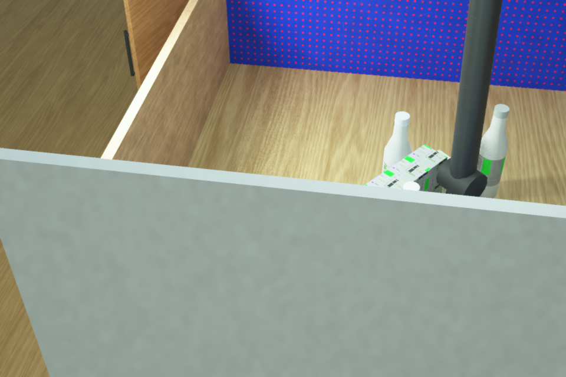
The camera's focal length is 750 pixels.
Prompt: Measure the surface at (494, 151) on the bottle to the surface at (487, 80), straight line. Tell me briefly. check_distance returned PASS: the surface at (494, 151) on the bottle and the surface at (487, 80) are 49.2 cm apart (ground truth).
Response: It comes to 49.2 cm.

